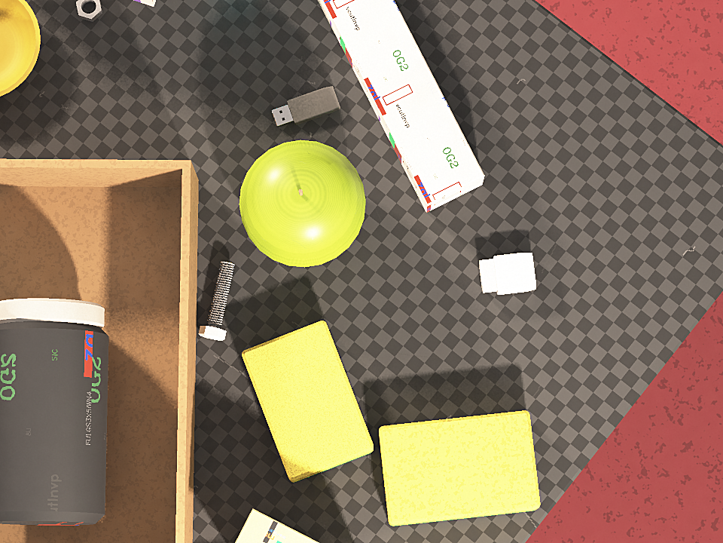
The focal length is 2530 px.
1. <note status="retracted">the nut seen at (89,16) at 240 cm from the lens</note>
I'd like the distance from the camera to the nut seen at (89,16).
Somewhere near 174 cm.
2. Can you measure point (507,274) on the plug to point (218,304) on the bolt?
Somewhere around 20 cm.
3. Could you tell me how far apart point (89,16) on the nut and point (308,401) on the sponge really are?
Around 31 cm.
